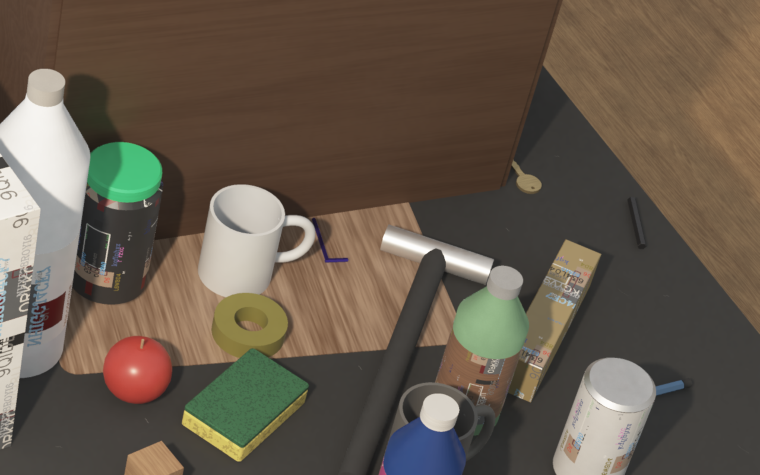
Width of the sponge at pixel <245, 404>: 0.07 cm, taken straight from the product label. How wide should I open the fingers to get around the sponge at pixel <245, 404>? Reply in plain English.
That 0.07 cm doesn't fit this picture. I'd estimate 0.07m.
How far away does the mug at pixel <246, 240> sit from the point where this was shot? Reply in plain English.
Approximately 2.1m.
